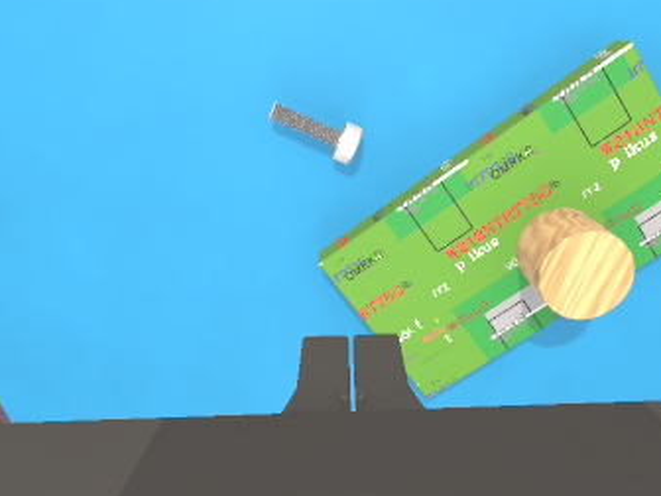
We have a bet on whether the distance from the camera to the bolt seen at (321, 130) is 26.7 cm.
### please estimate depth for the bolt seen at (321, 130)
31 cm

